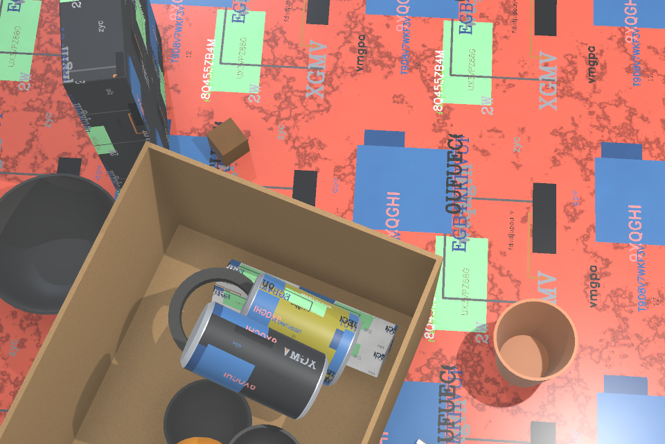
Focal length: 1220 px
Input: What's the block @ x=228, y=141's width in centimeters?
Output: 3.7 cm.
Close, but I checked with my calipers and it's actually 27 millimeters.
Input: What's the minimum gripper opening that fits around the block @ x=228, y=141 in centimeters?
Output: 2.7 cm.
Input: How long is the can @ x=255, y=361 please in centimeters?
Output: 9.1 cm.
